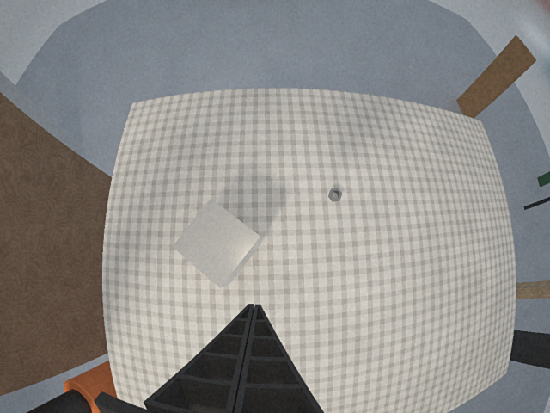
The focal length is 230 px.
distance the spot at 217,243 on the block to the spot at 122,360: 25.2 centimeters.
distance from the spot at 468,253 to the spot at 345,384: 28.9 centimeters.
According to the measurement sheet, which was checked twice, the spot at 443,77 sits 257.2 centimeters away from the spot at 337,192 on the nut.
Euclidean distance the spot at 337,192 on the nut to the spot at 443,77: 257.2 centimeters.
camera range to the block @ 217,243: 21.6 centimeters.
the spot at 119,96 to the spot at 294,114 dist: 191.6 centimeters.
